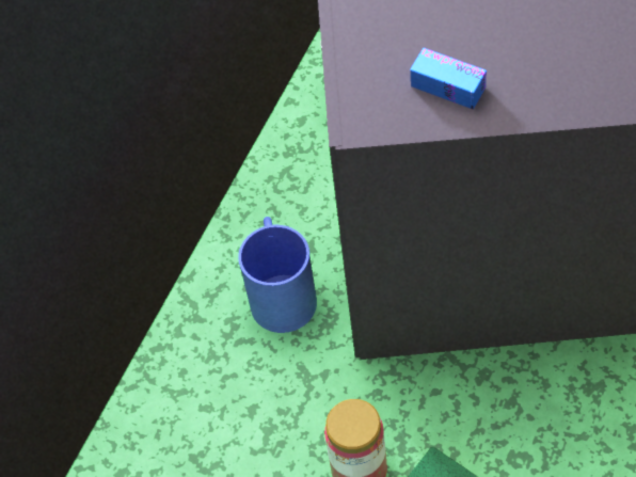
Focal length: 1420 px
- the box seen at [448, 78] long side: 0.07 metres.
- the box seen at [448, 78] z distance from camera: 1.32 metres.
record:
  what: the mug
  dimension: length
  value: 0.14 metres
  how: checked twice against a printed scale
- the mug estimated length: 0.14 metres.
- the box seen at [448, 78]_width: 0.04 metres.
